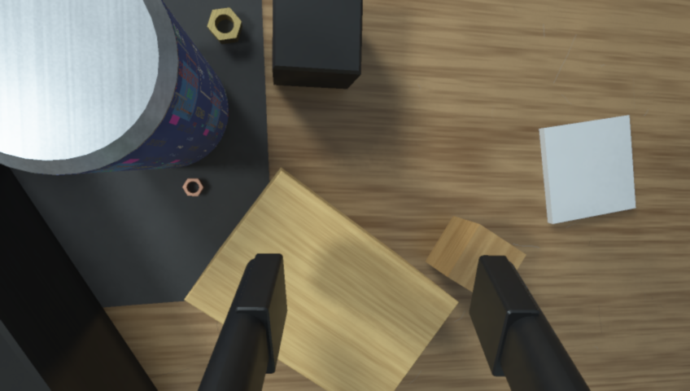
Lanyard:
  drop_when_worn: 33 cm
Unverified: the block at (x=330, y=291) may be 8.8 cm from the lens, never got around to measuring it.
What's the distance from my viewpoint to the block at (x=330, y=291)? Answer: 15.9 cm
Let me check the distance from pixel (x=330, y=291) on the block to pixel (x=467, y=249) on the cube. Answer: 9.9 cm
